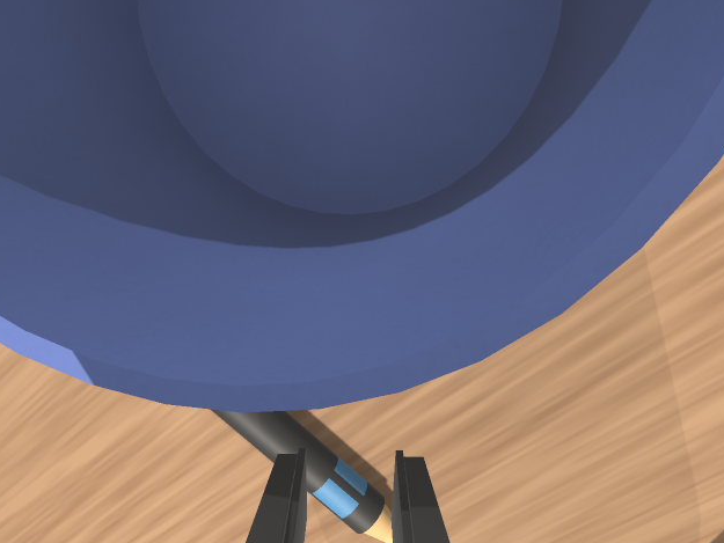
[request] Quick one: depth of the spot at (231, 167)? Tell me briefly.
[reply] I'd say 11.8 cm.
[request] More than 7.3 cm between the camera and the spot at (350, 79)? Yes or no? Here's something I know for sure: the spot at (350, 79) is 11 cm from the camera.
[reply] yes
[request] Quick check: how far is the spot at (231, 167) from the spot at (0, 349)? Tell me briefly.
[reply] 9.2 cm
